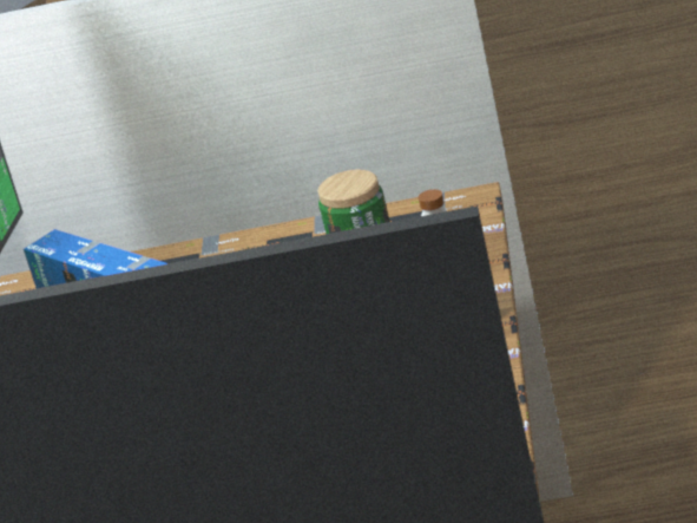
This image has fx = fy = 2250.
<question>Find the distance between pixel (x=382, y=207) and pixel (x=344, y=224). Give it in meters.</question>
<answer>~0.06 m</answer>
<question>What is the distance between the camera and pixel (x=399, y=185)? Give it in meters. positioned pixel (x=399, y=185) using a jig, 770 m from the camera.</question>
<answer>That 770 m doesn't fit this picture. I'd estimate 3.33 m.</answer>
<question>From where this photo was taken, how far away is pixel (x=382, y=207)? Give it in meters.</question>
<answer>~2.89 m</answer>
